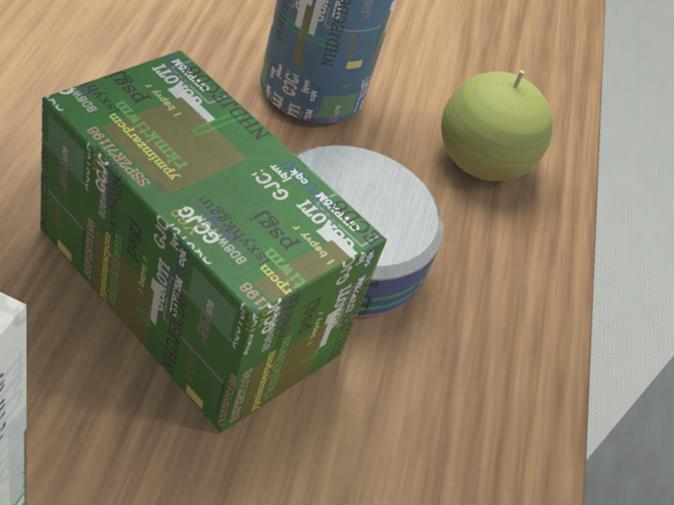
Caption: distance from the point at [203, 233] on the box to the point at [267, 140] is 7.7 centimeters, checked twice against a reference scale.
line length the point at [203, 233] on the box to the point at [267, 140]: 7.7 centimeters
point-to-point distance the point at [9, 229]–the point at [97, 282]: 6.7 centimeters
